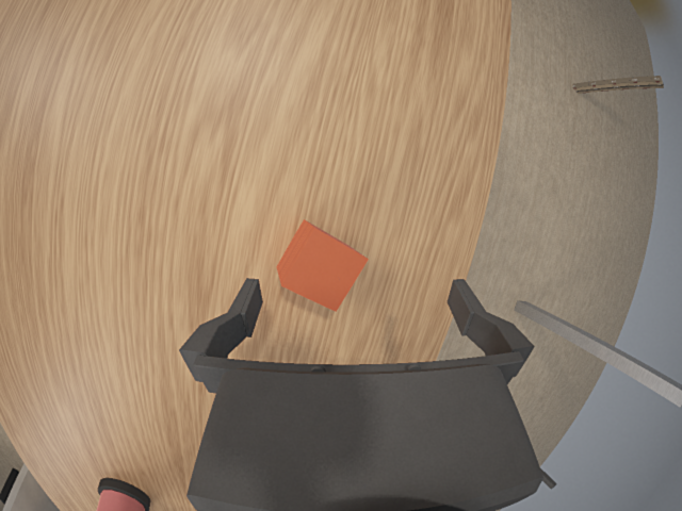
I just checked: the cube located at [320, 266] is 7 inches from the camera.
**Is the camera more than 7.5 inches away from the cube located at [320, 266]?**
No.

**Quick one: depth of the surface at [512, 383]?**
56.9 inches.

